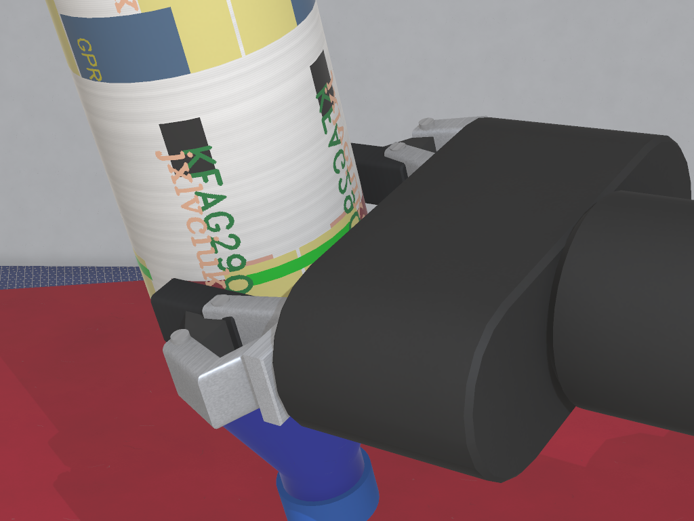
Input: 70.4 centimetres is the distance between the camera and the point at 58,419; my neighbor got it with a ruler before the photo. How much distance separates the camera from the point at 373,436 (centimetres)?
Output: 28.5 cm
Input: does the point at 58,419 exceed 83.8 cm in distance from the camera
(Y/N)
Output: N
